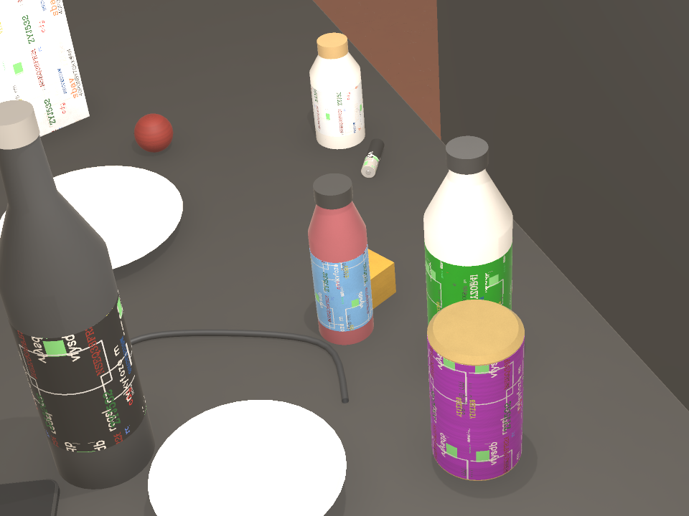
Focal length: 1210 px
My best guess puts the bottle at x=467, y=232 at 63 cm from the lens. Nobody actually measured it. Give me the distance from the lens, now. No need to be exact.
86 cm
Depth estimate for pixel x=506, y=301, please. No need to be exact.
92 cm
